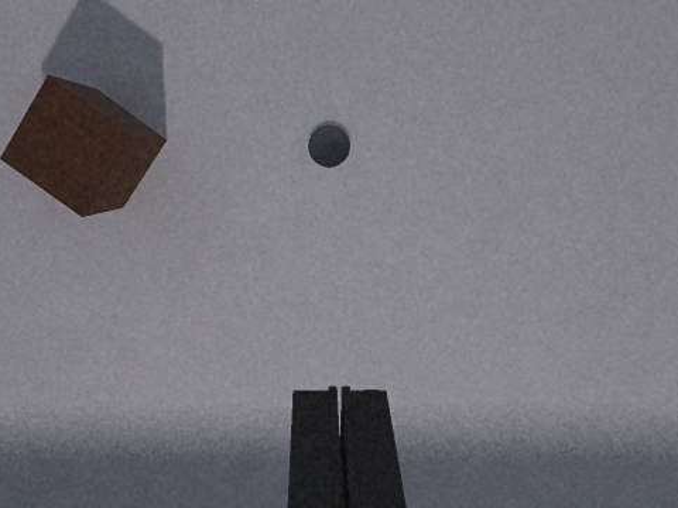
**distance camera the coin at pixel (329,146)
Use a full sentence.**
Seen from the camera, the coin at pixel (329,146) lies at a depth of 0.235 m.

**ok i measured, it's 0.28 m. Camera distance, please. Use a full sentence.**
The distance from the camera to the coin at pixel (329,146) is 0.28 m.

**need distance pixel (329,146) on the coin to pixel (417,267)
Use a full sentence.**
The straight-line distance between pixel (329,146) on the coin and pixel (417,267) is 0.089 m.

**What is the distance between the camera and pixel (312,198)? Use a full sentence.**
The range from the camera to pixel (312,198) is 0.288 m.

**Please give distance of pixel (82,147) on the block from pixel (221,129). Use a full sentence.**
In the real scene, pixel (82,147) on the block and pixel (221,129) are separated by 0.077 m, point to point.

